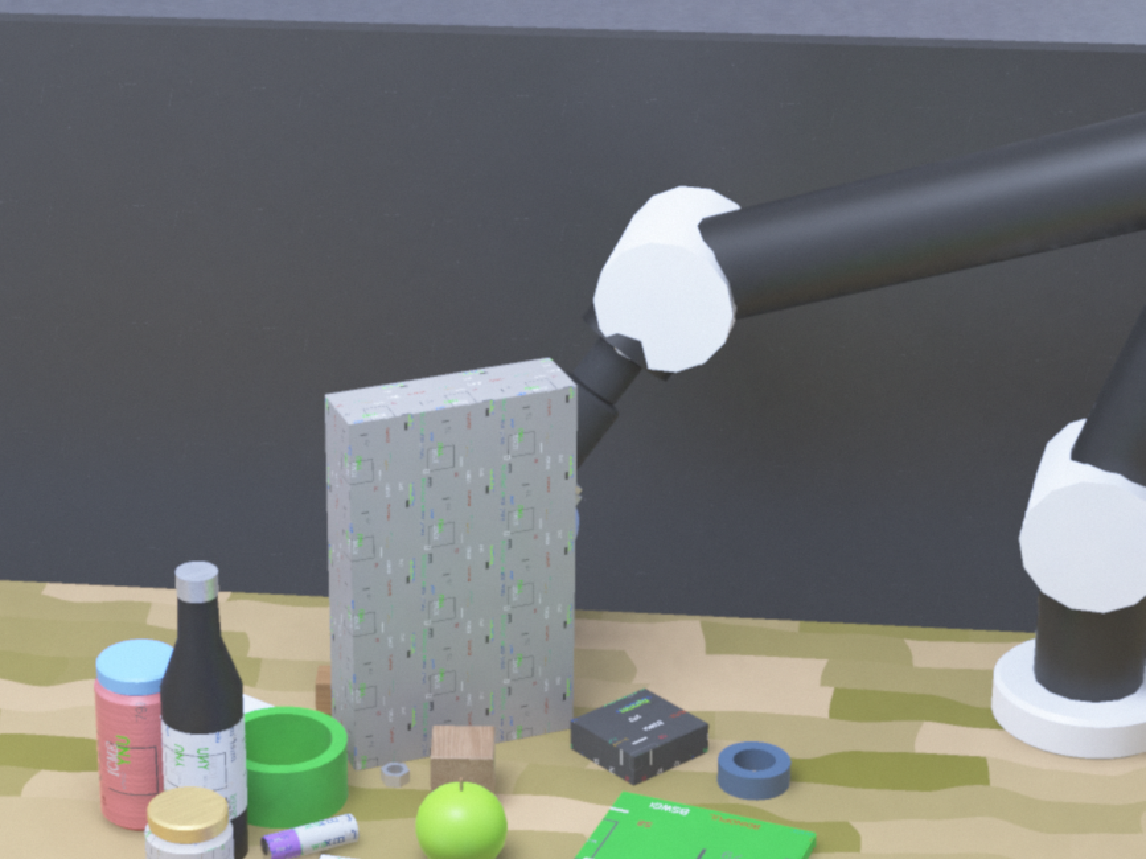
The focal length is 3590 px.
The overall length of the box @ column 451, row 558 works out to 0.9 feet.
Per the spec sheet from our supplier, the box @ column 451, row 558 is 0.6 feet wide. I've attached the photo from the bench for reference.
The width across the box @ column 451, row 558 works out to 0.6 feet.
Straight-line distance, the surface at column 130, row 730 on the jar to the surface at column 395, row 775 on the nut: 0.7 feet.
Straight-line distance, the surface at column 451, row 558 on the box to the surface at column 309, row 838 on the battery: 0.8 feet.
